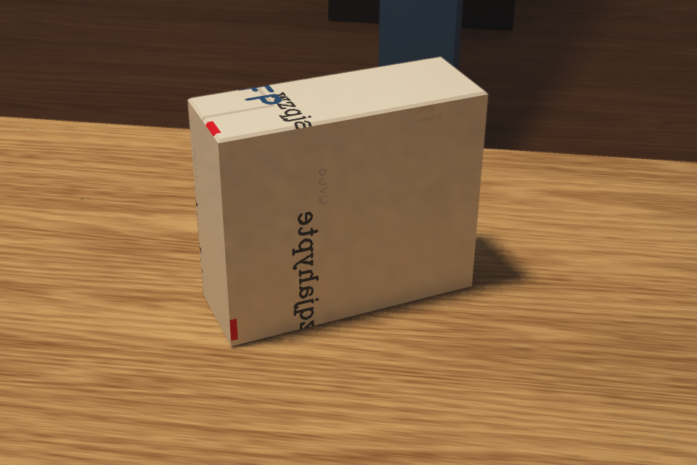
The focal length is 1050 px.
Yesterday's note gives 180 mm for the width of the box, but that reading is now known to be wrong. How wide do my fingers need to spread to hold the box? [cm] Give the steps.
Distance from the camera ≈ 32.4 cm
Edges: (197, 224), (480, 177)
Apparent size = √((480 - 197)² + (224 - 177)²) = 287 px
Physical size = distance from the camera × apparent size / focal length = 32.4 × 287 / 1050 = 8.9 cm
